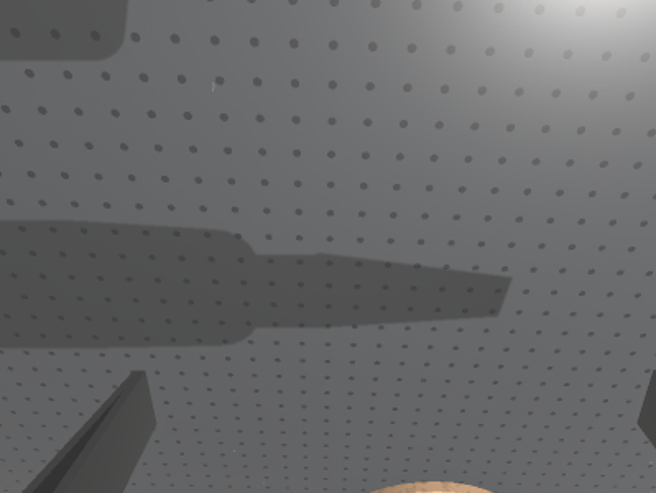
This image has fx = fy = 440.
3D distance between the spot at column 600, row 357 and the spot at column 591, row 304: 2.5 centimetres
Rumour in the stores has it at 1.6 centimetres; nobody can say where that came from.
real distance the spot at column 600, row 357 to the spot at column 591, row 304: 2.5 centimetres
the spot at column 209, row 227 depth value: 11.9 centimetres
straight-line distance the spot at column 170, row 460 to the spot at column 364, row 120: 16.3 centimetres
